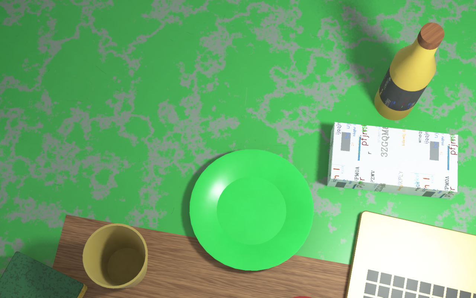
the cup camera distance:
101.3cm
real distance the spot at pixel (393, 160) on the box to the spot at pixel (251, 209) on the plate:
22.1cm
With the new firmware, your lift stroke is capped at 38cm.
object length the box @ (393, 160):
18.8cm
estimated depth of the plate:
103.5cm
